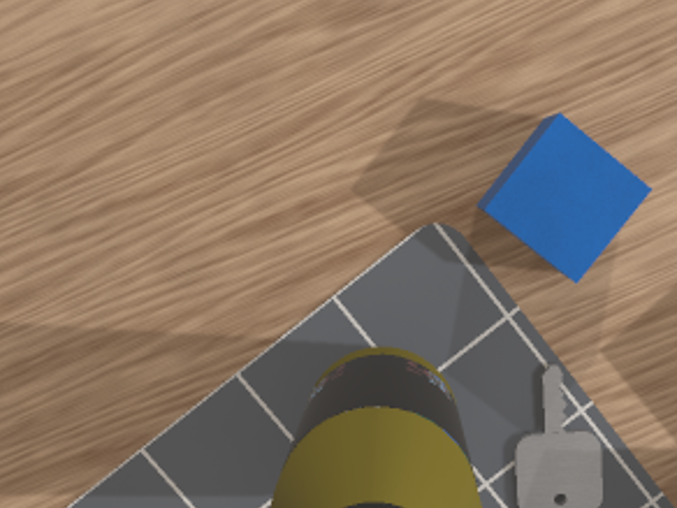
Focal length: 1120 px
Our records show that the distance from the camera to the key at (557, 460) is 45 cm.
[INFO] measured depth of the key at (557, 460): 45 cm
